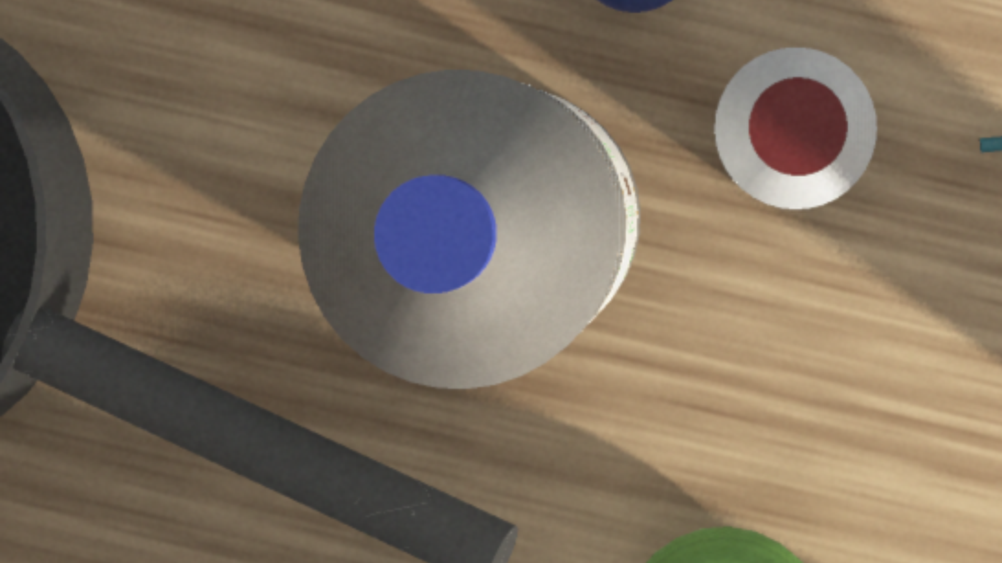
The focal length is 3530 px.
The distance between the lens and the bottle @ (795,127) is 106.8 centimeters.
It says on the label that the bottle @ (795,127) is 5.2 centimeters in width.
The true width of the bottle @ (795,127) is 5.2 centimeters.
